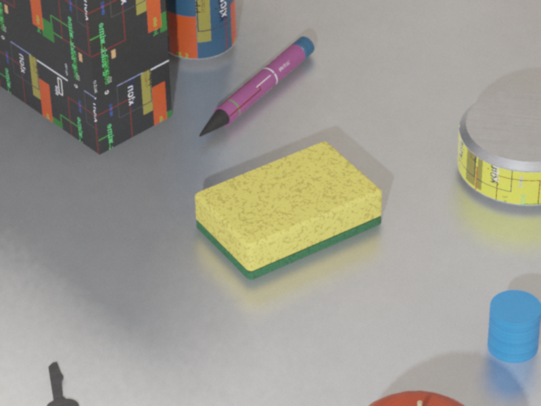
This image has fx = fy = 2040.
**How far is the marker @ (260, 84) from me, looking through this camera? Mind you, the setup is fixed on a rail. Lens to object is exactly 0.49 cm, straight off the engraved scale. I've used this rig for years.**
0.49 cm can't be right. It looks like about 134.8 cm.

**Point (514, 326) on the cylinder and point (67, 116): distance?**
about 34.8 cm

